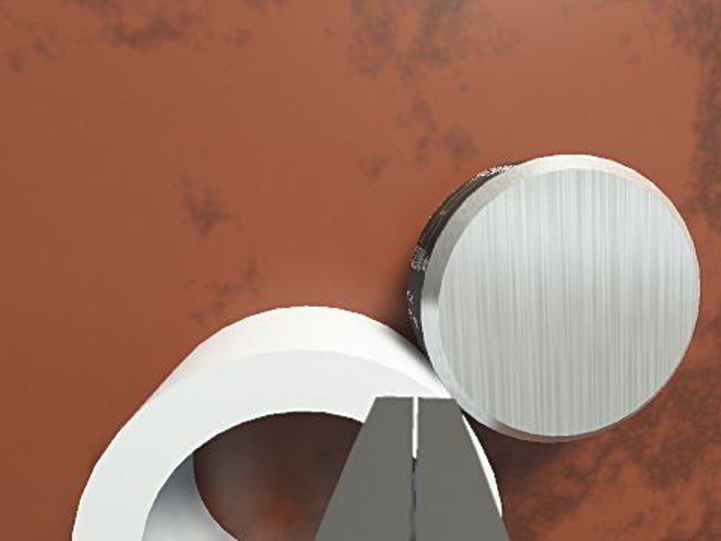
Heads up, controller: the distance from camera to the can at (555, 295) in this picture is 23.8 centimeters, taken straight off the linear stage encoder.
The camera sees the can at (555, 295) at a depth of 23.8 centimeters.
